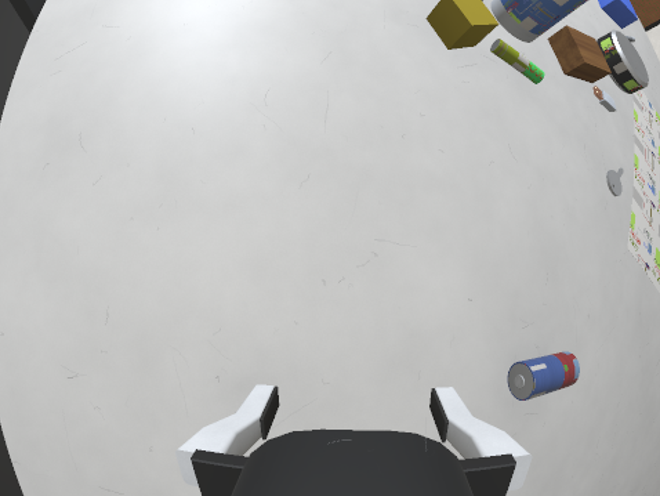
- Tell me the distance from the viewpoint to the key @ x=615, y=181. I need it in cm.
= 25.3
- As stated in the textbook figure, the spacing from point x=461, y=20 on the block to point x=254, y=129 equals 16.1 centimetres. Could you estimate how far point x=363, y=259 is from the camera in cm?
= 18.1
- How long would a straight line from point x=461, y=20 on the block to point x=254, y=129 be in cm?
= 16.1
